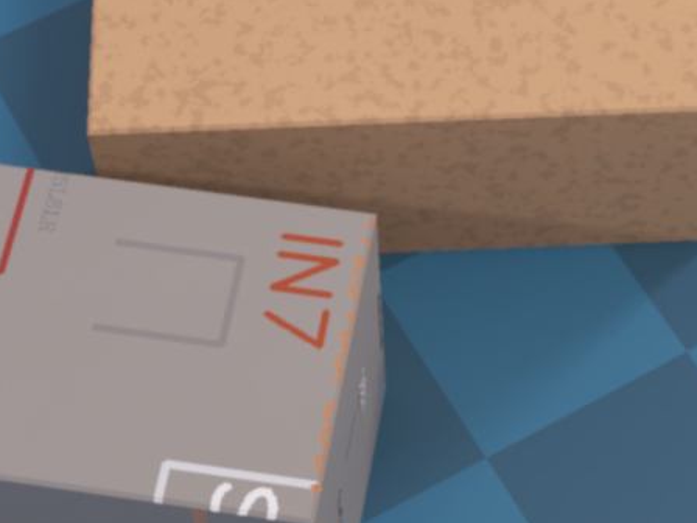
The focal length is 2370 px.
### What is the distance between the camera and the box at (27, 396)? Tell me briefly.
It's roughly 17 inches from the lens.

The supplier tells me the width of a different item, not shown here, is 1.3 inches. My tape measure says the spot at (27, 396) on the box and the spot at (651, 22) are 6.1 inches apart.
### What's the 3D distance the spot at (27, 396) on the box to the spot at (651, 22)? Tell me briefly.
Using the given value, 6.1 inches.

